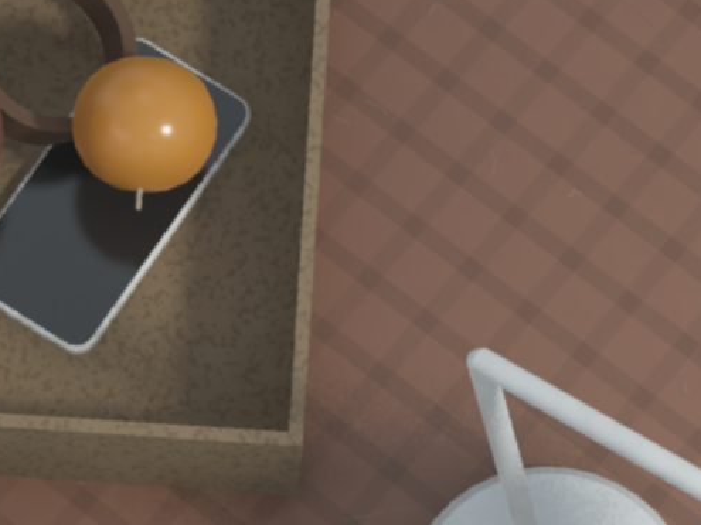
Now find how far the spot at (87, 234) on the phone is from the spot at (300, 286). 13 centimeters
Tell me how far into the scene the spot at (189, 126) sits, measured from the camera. 305 centimeters
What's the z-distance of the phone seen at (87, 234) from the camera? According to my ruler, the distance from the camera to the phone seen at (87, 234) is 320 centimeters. 320 centimeters
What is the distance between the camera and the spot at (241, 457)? 312 centimeters
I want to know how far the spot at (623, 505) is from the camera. 315 centimeters
